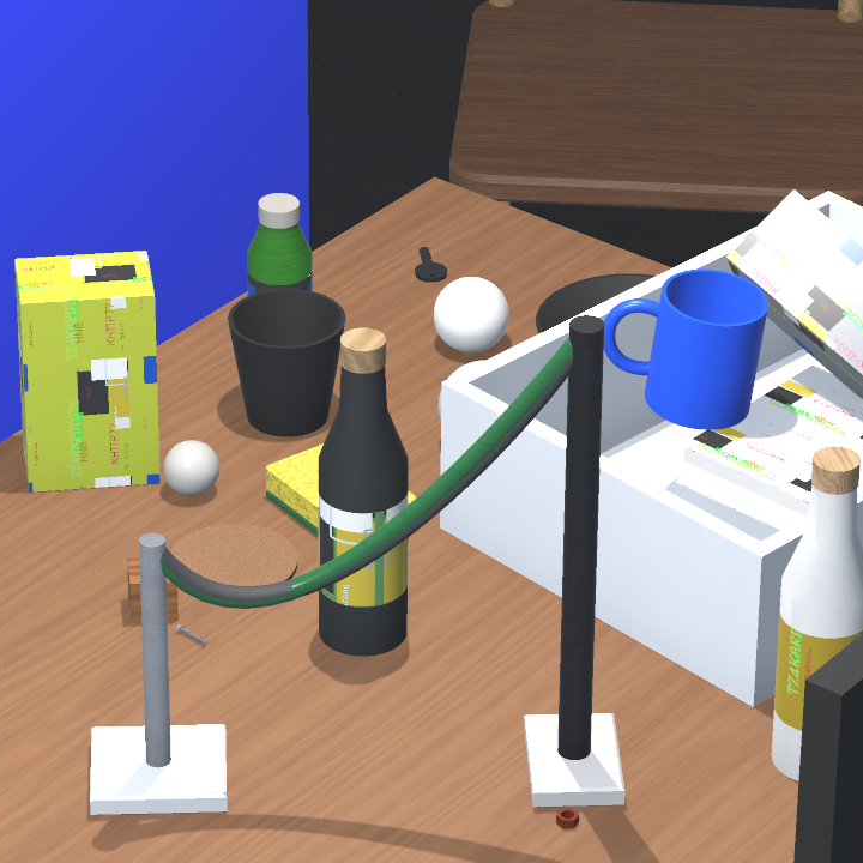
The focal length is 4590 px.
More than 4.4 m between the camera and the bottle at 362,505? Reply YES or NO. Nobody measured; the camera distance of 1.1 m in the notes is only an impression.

NO

